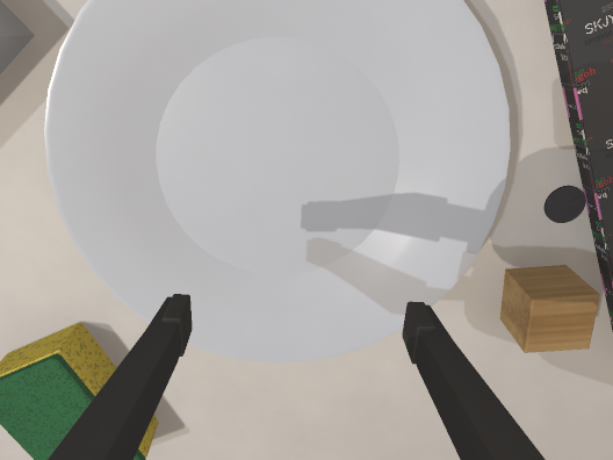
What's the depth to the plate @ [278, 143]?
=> 23.2 centimetres
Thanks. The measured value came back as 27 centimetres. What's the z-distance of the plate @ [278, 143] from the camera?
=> 27 centimetres
